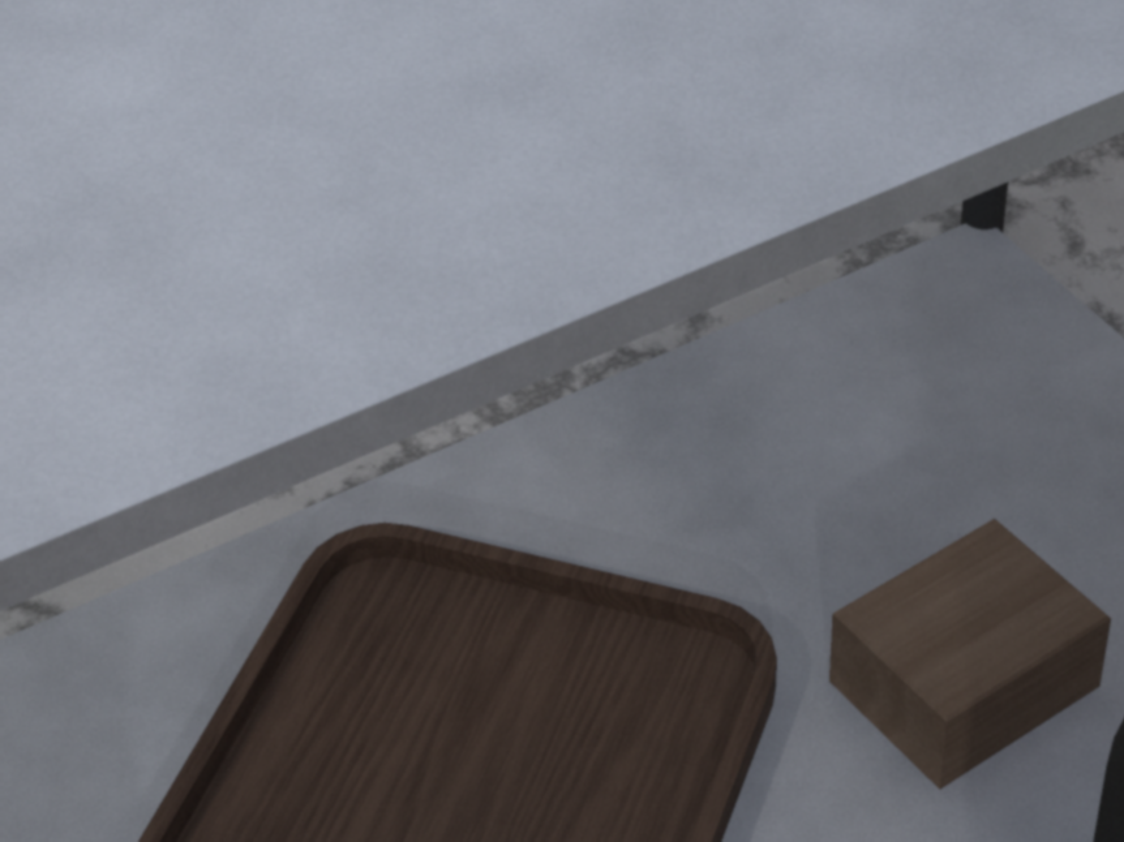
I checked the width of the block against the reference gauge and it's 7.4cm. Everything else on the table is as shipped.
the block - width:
7.4cm
